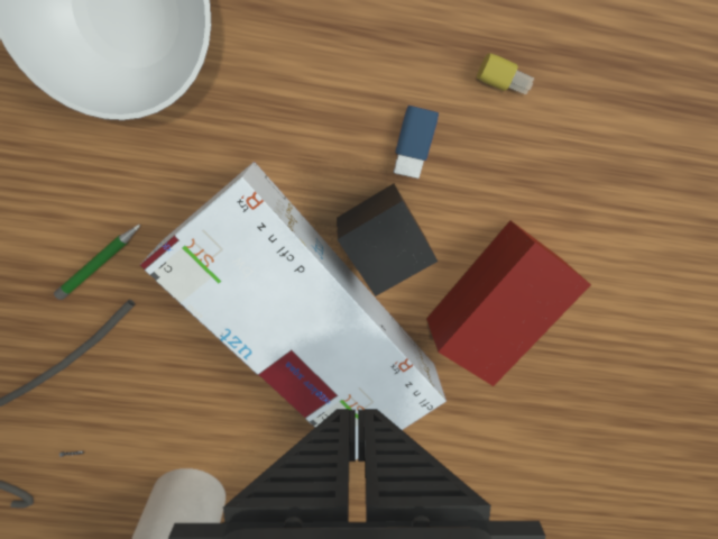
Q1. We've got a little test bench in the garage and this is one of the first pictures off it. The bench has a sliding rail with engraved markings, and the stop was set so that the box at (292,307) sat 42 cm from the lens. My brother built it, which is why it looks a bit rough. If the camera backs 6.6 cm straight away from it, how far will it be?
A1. 48.6 cm

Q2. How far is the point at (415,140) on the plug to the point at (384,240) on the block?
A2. 9.1 cm

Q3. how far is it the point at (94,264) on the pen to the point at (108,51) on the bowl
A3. 18.4 cm

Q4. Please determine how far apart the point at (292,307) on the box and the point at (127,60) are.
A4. 23.7 cm

